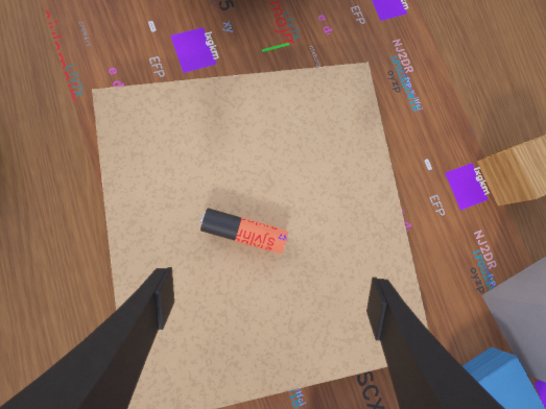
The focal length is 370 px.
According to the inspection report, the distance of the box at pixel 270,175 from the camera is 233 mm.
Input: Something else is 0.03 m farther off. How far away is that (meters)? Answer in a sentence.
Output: That comes to 0.263 m.
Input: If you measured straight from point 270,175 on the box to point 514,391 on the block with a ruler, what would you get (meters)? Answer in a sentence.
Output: The segment joining point 270,175 on the box and point 514,391 on the block has a length of 0.202 m.
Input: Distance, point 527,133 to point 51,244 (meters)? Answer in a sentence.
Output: In the real scene, point 527,133 and point 51,244 are separated by 0.353 m, point to point.
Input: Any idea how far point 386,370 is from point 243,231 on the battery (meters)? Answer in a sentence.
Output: Going straight from point 243,231 on the battery to point 386,370 covers 0.137 m.
